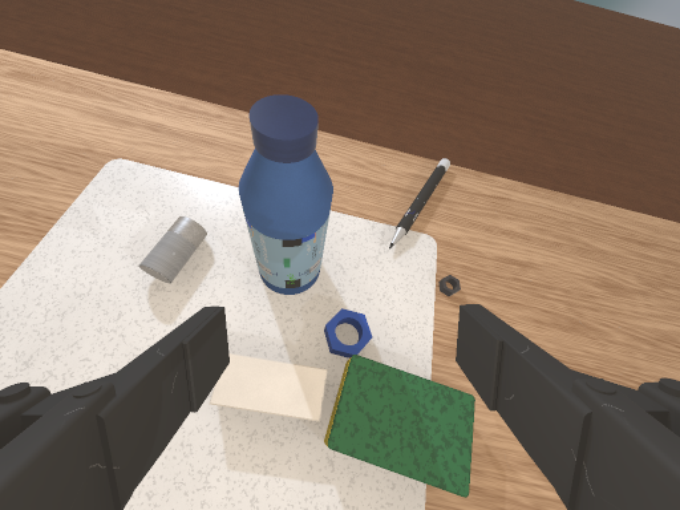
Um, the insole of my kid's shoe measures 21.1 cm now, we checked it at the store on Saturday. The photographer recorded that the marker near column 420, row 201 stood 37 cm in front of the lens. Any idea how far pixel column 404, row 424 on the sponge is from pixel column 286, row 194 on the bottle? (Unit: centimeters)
19.5
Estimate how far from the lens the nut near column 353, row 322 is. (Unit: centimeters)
28.8
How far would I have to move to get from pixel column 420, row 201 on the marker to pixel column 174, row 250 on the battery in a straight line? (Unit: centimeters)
28.1
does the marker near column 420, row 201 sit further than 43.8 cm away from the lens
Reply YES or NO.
NO
